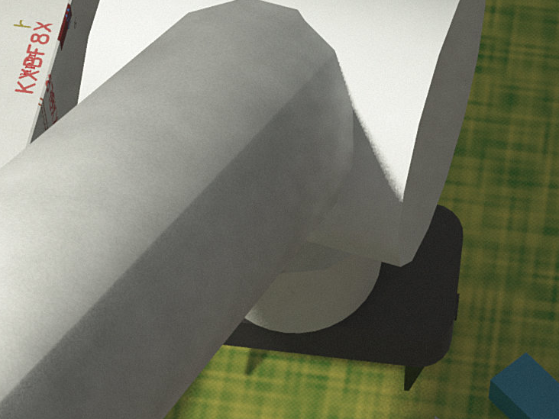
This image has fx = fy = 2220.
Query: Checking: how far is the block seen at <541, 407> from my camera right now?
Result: 0.97 m
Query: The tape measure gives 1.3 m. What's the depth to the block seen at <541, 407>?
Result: 1.3 m
